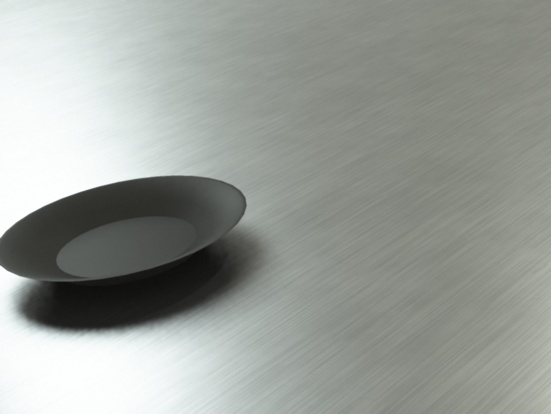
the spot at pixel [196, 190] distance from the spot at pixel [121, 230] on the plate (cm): 5.8
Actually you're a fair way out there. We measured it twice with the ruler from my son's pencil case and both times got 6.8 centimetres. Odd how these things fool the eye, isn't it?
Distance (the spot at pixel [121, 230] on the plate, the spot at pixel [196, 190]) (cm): 6.8
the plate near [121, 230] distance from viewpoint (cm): 80.3
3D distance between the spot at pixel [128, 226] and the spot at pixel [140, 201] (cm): 3.2
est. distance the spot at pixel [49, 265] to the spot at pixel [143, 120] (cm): 37
